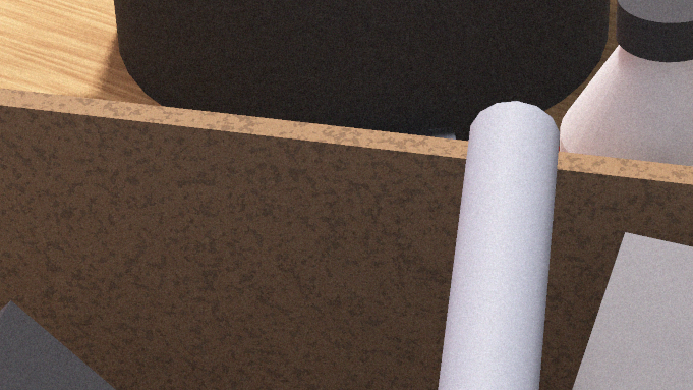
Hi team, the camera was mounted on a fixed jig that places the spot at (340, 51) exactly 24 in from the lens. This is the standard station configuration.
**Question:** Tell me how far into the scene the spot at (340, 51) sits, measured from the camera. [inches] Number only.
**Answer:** 24

